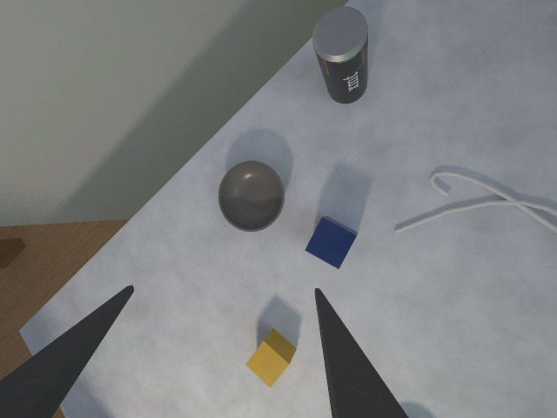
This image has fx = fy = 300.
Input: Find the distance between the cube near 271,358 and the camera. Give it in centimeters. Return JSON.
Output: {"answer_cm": 40.2}
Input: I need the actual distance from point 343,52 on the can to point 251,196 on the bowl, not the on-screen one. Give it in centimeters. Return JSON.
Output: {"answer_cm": 23.5}
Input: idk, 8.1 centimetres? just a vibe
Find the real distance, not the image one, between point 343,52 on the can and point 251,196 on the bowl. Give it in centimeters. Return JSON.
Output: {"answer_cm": 23.5}
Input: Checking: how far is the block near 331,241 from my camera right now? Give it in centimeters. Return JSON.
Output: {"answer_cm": 37.5}
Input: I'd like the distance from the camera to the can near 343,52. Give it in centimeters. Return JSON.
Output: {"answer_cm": 28.5}
